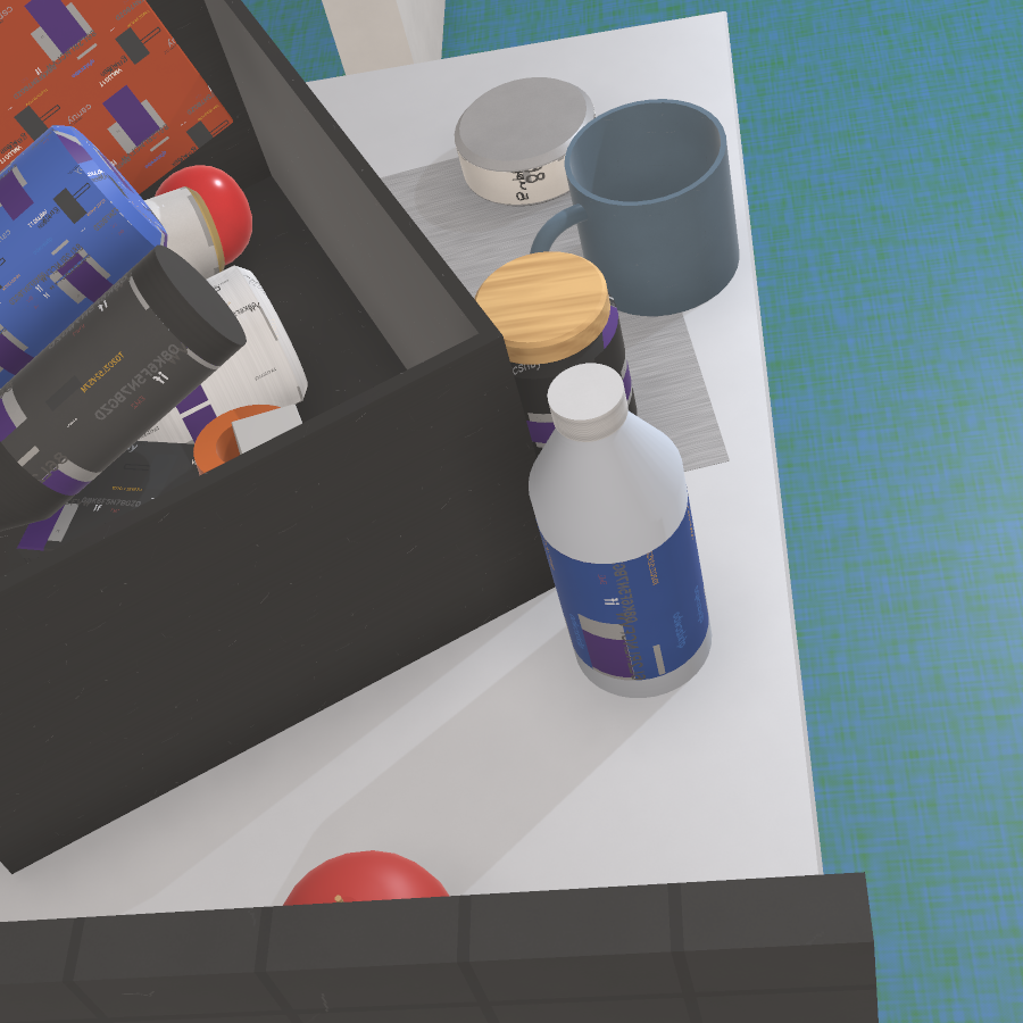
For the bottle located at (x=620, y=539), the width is 6.2 cm.
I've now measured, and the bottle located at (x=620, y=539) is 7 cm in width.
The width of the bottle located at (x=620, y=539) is 7 cm.
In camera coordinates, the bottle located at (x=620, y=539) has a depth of 75.2 cm.
